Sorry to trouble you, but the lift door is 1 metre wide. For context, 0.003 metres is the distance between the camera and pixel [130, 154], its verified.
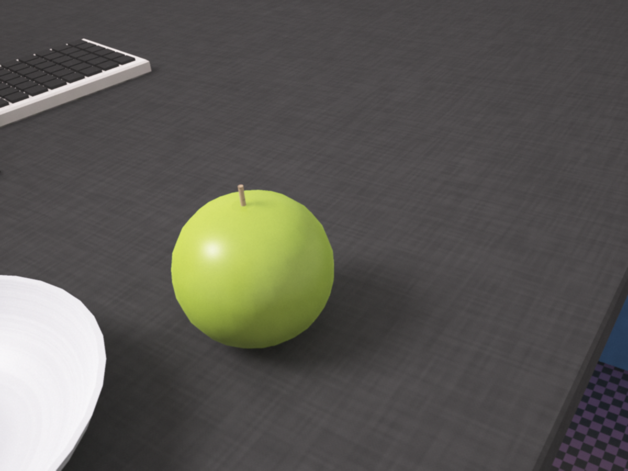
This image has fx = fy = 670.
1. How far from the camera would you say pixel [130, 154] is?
0.003 metres can't be right. It looks like about 0.53 metres.
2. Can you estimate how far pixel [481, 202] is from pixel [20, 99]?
About 0.424 metres
